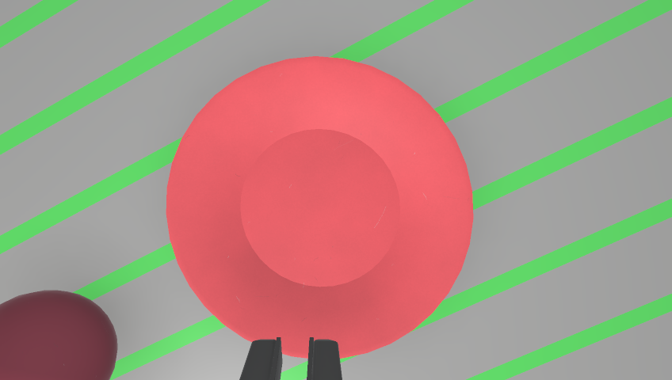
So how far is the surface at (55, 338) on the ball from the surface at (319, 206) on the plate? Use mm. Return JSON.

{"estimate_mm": 133}

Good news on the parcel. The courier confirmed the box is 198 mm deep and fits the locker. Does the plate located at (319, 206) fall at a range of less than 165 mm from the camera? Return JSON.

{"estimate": false}

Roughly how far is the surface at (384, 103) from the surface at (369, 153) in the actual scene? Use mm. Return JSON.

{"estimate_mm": 27}

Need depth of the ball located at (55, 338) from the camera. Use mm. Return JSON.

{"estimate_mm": 181}

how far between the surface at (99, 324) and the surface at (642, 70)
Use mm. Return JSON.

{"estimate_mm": 291}

